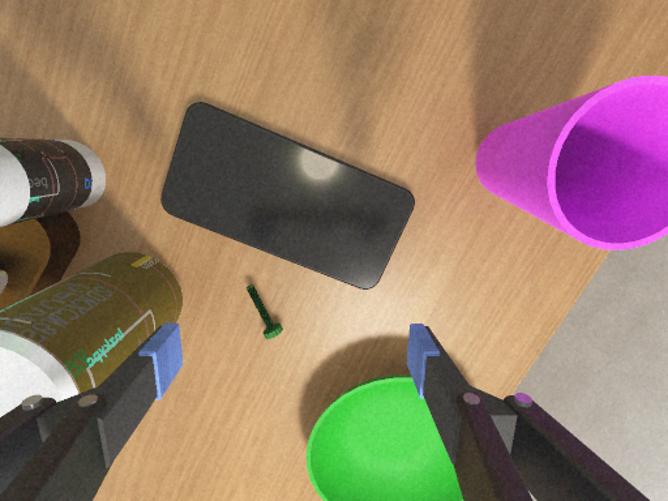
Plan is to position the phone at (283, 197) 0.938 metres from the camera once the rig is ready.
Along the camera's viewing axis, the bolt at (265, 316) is 0.265 metres out.
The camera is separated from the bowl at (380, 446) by 0.303 metres.
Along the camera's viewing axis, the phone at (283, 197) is 0.244 metres out.
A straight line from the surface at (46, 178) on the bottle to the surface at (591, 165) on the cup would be 0.296 metres long.
